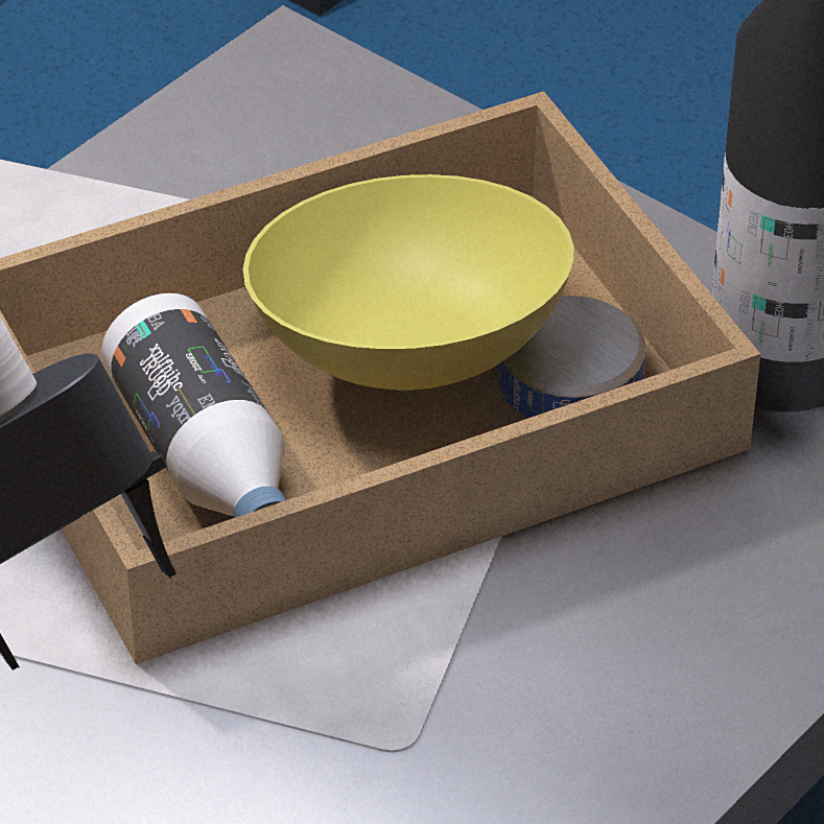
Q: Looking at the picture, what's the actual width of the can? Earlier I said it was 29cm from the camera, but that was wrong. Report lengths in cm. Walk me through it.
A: Distance ≈ 178.4 cm
Endpoints: (497, 373), (637, 326)
Apparent span = √((637 − 497)² + (373 − 326)²) = 148 px
Focal length ≈ 3090 px
Actual span = distance × apparent span / focal length = 178.4 × 148 / 3090 = 8.5 cm
